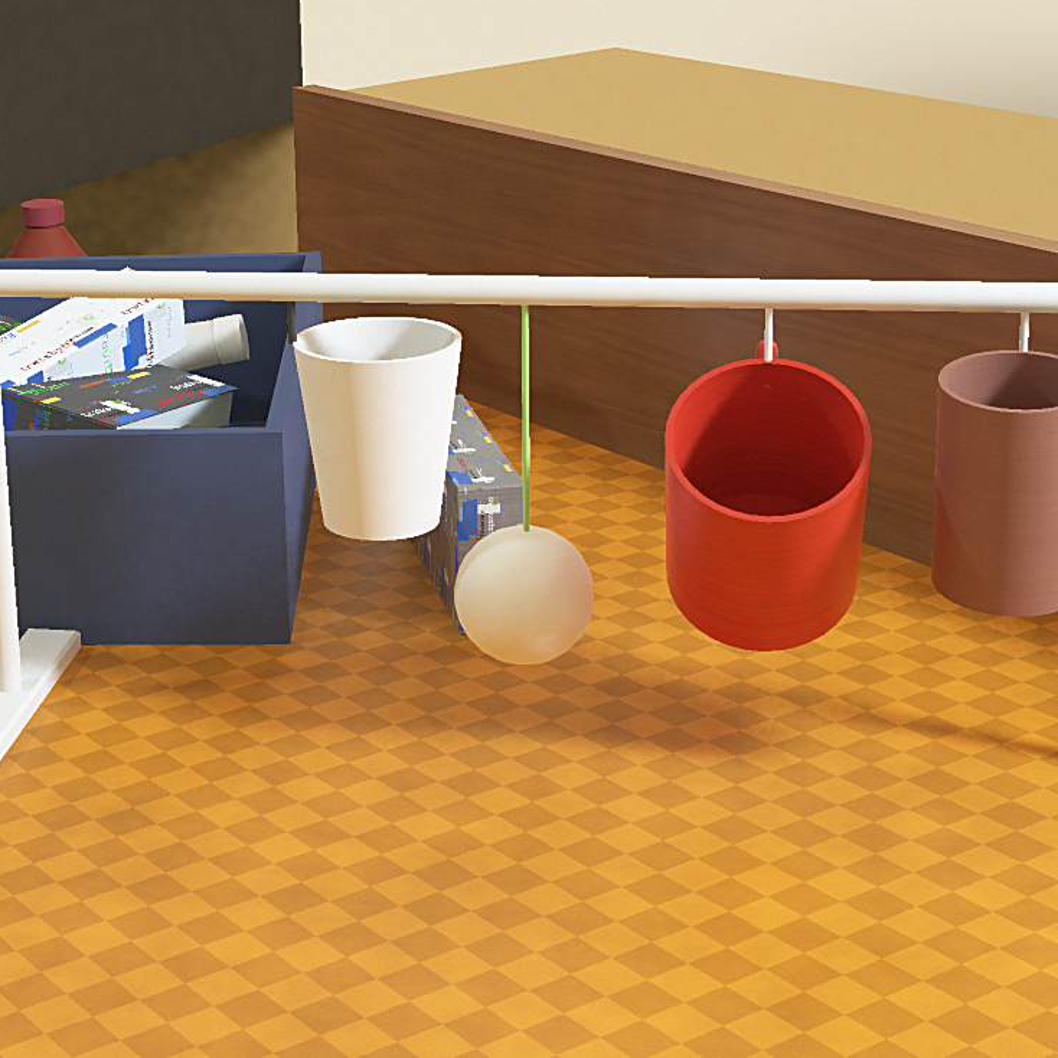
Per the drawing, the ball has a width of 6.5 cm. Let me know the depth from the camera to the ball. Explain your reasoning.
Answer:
Real span = 6.5 cm (your figure)
Opposite edges: (454, 594), (593, 594)
Apparent span = 593 - 454 = 139 px
Focal length ≈ 2490 px
Distance from the camera = focal length · real span / apparent span = 2490 · 6.5 / 139 = 116.4 cm
